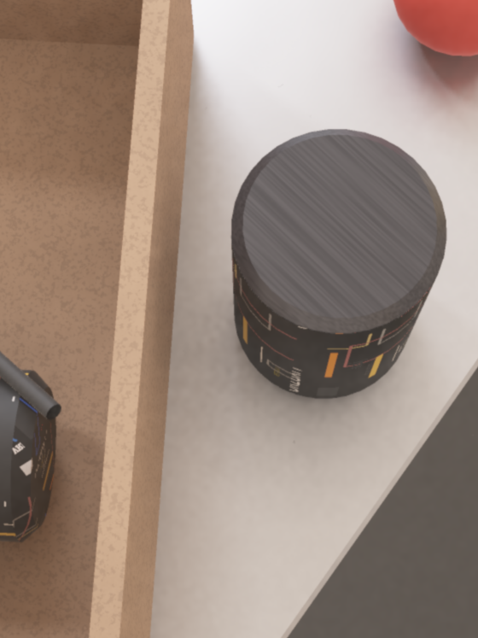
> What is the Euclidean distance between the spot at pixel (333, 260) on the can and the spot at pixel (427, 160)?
Somewhere around 146 mm.
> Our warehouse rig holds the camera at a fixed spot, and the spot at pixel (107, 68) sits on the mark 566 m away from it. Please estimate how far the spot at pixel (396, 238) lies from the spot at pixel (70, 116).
The distance is about 192 mm.
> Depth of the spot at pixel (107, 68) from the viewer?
566 m can't be right. It looks like about 566 mm.
